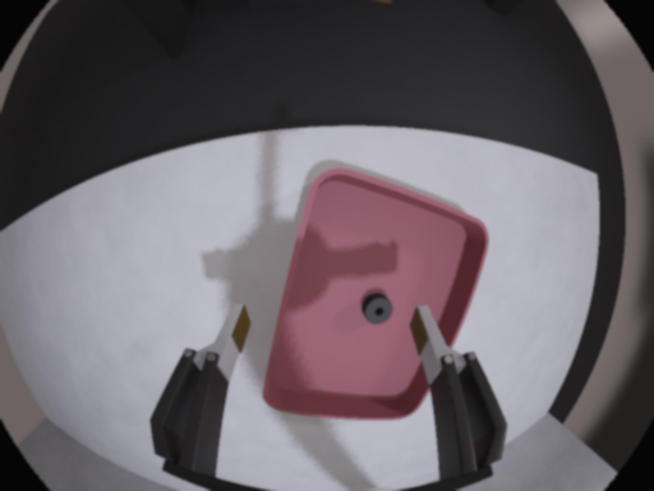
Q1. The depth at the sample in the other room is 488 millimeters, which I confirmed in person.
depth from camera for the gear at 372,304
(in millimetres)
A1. 194 millimeters

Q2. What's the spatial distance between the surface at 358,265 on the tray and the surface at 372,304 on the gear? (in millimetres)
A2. 37 millimeters

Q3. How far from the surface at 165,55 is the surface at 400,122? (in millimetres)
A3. 1201 millimeters

